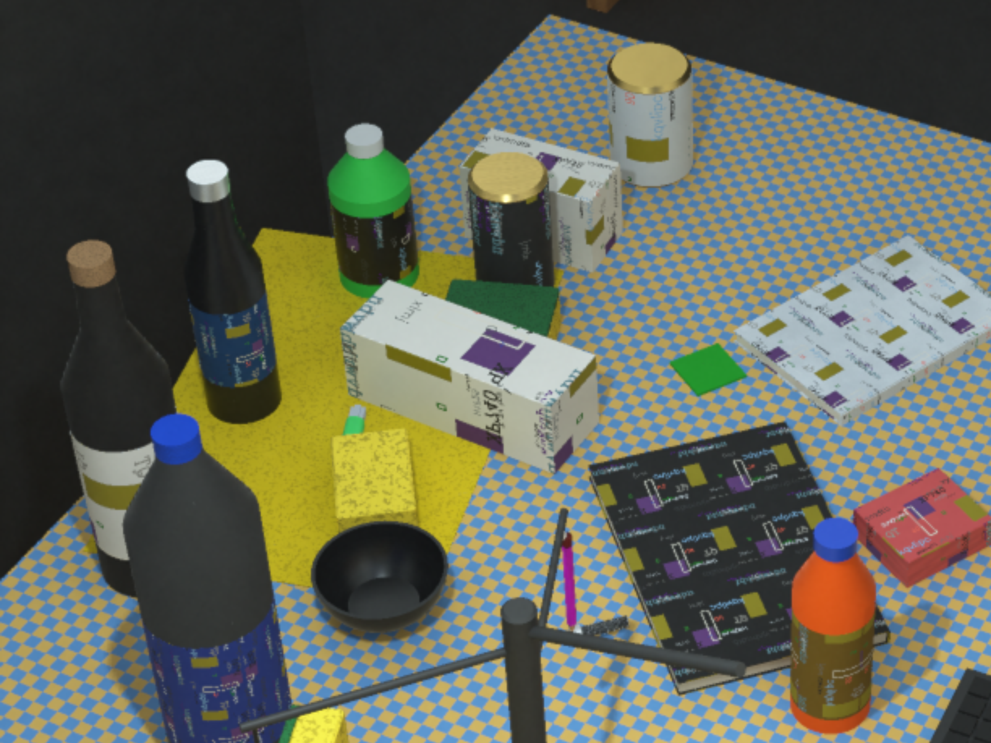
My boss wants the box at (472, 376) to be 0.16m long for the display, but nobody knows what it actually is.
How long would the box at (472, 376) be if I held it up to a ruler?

0.21m

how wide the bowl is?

0.1m

